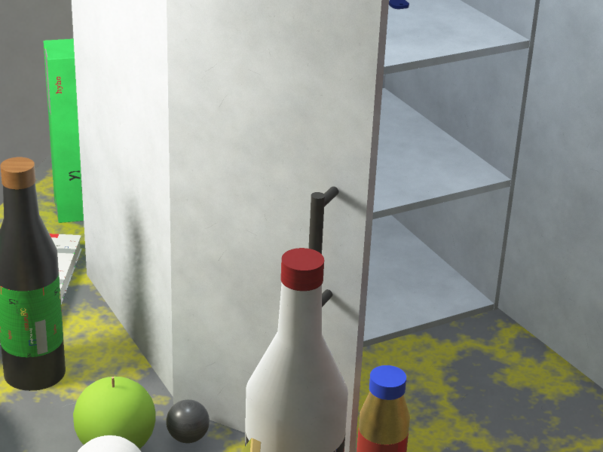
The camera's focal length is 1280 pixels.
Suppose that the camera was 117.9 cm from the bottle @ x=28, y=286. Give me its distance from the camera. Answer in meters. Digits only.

1.179

